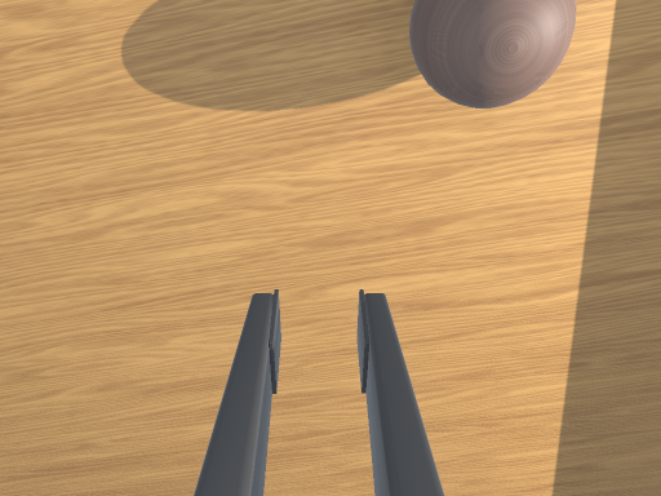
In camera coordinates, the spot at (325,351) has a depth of 15 inches.
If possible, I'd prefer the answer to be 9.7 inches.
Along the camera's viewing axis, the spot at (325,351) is 15 inches out.
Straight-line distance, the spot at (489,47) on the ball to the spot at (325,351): 9.8 inches.
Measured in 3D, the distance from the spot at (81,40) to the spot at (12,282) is 6.8 inches.
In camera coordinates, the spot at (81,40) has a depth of 9.9 inches.
